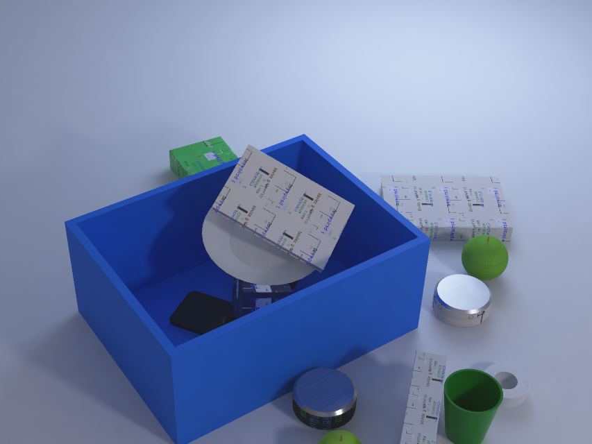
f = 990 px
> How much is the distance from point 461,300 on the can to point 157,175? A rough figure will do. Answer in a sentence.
The distance is about 0.6 metres.
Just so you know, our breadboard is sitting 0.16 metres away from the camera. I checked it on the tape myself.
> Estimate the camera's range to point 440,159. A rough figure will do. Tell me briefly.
Close to 1.8 metres.
